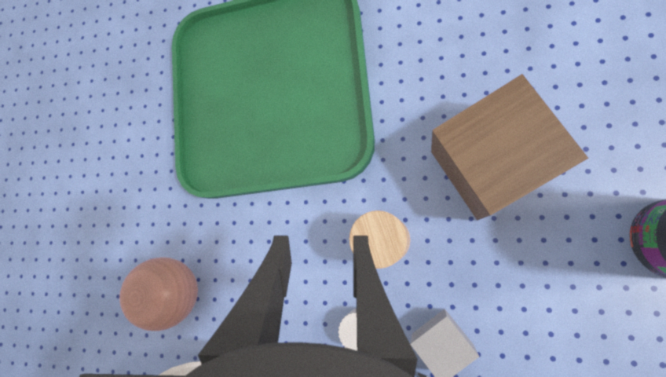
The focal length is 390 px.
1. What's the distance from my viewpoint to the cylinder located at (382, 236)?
9.6 inches
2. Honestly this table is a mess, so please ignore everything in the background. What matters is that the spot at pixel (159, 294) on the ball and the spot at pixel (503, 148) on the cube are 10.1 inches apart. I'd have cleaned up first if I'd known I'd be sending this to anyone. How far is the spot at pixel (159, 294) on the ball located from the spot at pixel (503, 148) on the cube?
10.1 inches
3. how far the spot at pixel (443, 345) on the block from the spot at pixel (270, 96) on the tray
9.4 inches
